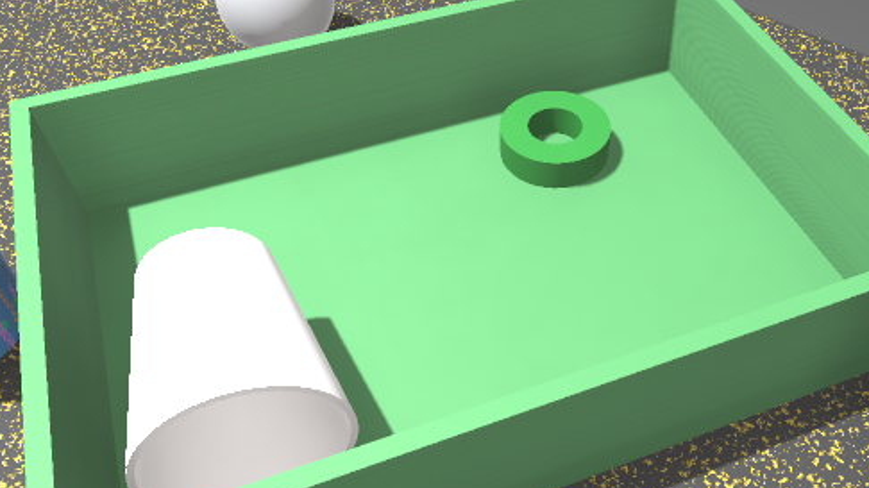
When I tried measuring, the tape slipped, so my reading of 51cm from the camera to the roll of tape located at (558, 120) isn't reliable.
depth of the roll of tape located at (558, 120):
50.8cm.
